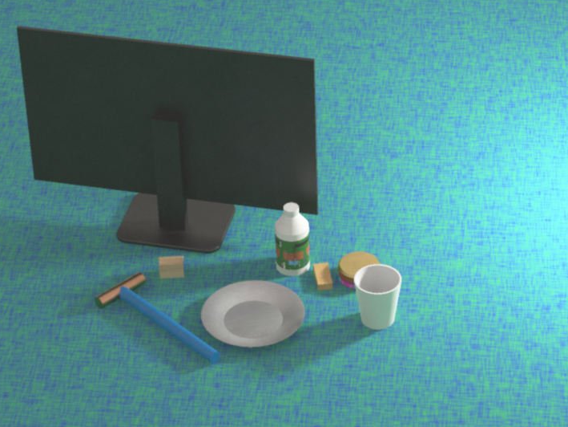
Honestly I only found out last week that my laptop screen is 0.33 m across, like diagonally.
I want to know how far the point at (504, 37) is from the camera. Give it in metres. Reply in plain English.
Depth: 5.25 m.
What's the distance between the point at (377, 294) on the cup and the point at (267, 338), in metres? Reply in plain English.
Approximately 0.23 m.
